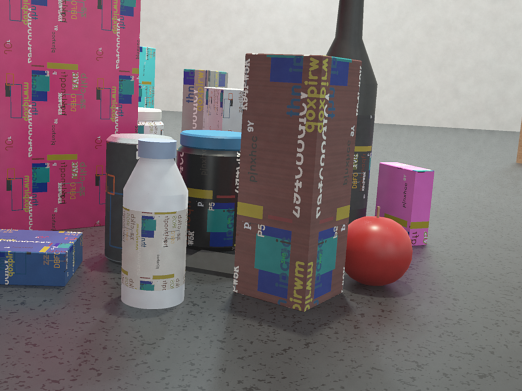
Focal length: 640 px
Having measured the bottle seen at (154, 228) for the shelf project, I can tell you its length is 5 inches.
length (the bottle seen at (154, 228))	5 inches
